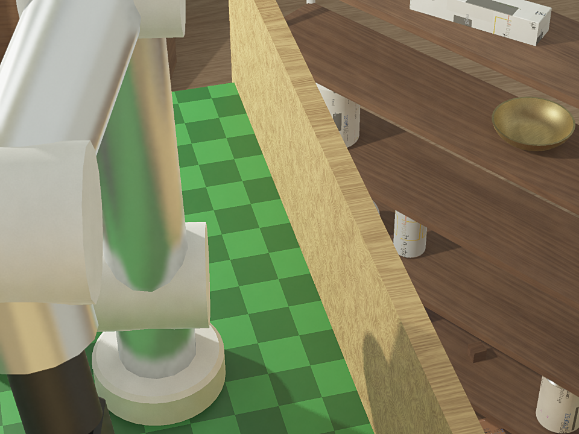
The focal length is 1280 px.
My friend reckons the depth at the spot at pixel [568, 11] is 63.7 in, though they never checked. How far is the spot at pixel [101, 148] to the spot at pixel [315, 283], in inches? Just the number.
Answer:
14.9
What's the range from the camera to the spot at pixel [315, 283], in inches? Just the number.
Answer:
46.1
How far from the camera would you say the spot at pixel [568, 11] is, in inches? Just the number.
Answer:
130.7
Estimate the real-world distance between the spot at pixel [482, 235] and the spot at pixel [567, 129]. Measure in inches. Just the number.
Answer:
8.2
